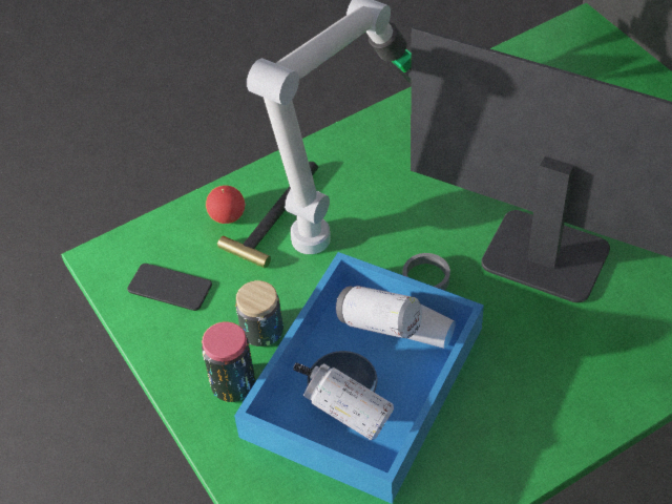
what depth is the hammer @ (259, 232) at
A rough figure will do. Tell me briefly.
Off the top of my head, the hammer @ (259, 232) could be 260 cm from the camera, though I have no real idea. The hammer @ (259, 232) sits about 233 cm away.
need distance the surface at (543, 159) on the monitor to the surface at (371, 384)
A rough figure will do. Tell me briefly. About 51 cm apart.
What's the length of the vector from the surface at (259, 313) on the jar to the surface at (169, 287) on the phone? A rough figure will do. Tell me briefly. It's about 26 cm.
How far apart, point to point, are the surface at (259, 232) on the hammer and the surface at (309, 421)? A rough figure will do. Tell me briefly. 44 cm
